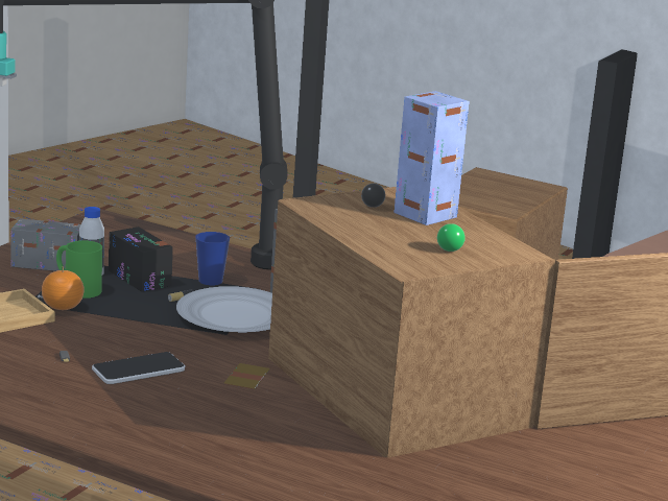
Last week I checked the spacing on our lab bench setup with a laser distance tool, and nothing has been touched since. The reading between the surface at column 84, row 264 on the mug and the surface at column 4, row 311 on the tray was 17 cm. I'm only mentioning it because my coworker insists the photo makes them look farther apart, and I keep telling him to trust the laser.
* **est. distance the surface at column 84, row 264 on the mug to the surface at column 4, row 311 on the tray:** 17 cm
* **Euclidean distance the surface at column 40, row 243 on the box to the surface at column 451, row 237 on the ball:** 95 cm
